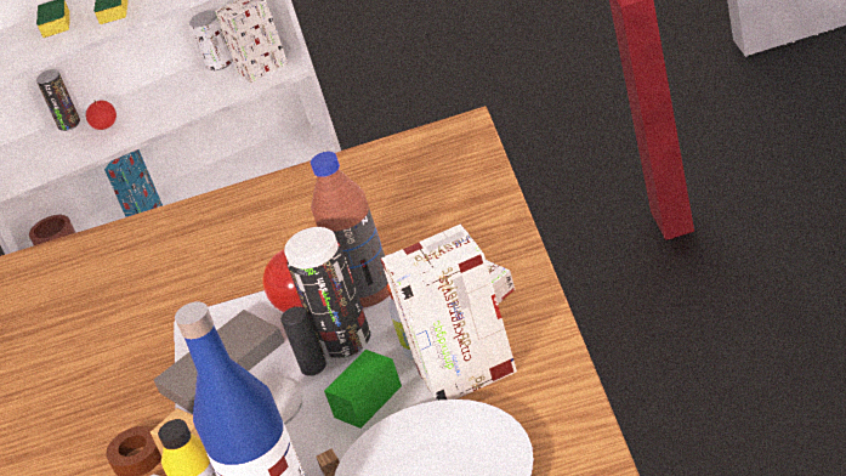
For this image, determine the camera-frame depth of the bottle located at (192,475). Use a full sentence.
The z-distance from the camera to the bottle located at (192,475) is 152 cm.

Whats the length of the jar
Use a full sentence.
The span of the jar along its longest direction is 15 cm.

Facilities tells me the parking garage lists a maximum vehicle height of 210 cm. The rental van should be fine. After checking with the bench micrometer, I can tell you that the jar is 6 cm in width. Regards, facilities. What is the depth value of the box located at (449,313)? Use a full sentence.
Relative to the camera, the box located at (449,313) sits at a depth of 155 cm.

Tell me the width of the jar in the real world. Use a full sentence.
The jar has a width of 6 cm.

